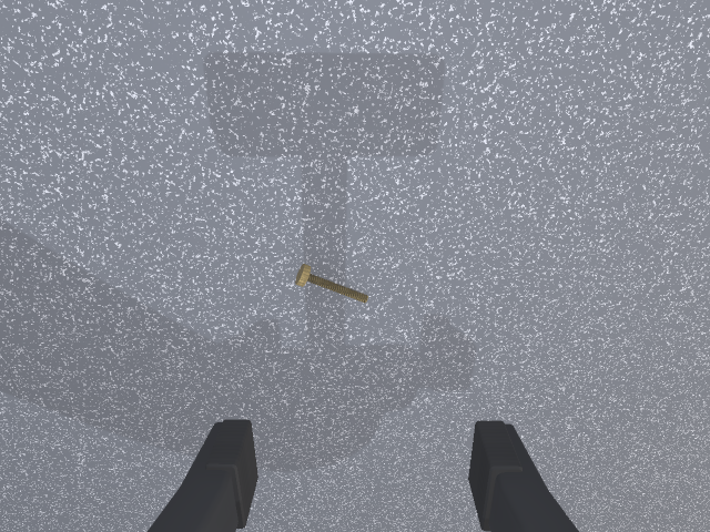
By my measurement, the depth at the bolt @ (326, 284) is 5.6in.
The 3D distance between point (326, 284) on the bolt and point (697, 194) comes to 4.7in.
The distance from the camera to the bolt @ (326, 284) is 5.6in.
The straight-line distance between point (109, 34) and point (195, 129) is 1.1in.
